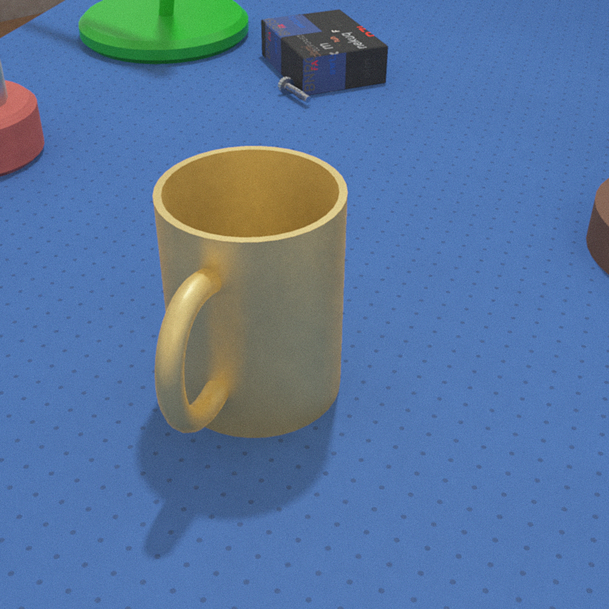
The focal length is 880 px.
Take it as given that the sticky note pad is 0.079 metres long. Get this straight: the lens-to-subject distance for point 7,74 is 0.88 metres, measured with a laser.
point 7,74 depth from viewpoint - 0.88 metres
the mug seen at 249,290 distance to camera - 0.42 metres
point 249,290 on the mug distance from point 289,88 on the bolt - 0.46 metres
